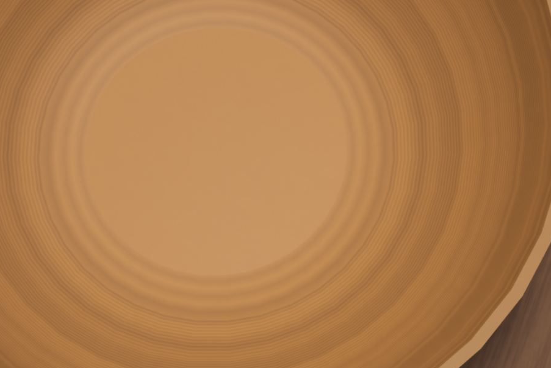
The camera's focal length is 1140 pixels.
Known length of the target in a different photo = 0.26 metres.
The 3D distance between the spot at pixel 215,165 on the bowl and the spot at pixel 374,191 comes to 0.047 metres.
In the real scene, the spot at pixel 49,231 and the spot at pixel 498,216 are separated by 0.126 metres, point to point.
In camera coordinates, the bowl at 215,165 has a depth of 0.333 metres.
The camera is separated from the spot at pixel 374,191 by 0.329 metres.
